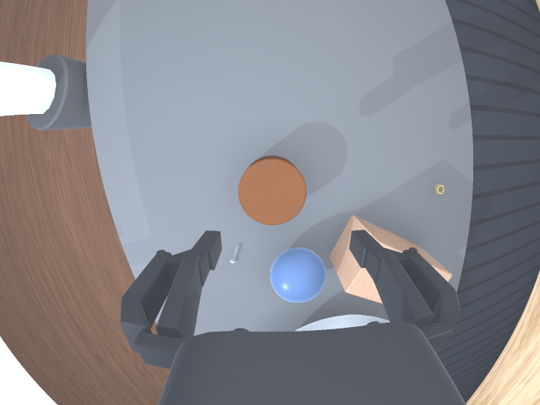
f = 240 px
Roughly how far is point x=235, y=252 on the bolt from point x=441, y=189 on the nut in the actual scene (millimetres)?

Approximately 224 mm.

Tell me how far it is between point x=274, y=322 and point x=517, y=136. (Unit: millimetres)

About 404 mm, straight-line.

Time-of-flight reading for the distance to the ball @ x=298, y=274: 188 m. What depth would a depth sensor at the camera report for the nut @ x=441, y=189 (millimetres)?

214 mm or so.

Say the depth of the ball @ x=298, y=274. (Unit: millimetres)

I think there's been a mix-up: it looks like 188 mm, not 188 m.

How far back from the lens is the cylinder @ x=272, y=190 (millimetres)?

Estimated at 186 mm.

